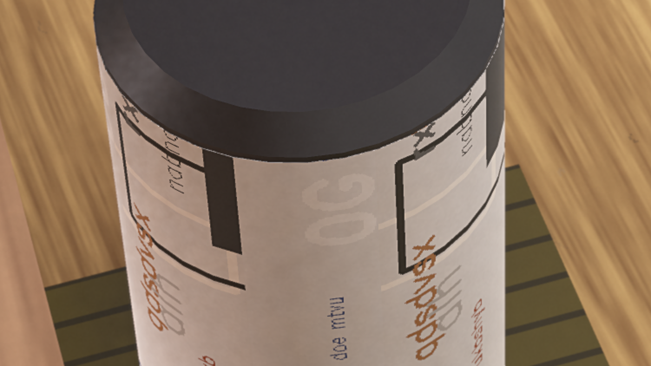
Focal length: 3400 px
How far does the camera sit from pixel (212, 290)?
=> Roughly 44.7 centimetres from the viewpoint.
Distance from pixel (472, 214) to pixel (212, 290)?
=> approx 3.6 centimetres
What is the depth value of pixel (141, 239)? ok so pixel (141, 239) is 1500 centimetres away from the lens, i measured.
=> About 45.3 centimetres, going by the photo. Is 1500 centimetres a typo?
